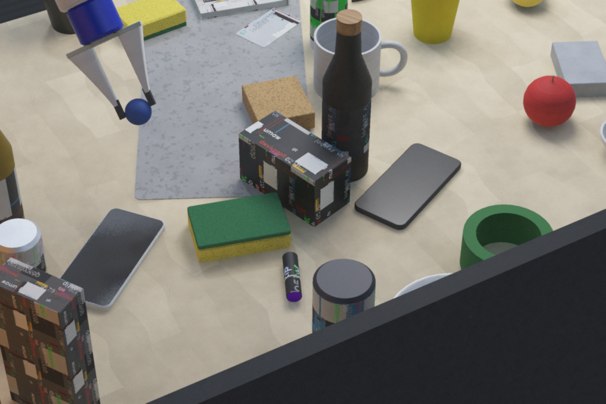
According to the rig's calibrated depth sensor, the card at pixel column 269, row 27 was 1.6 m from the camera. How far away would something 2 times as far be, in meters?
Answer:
That would be 3.2 m.
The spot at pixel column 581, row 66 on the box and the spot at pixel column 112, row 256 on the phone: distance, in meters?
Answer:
It comes to 0.57 m.
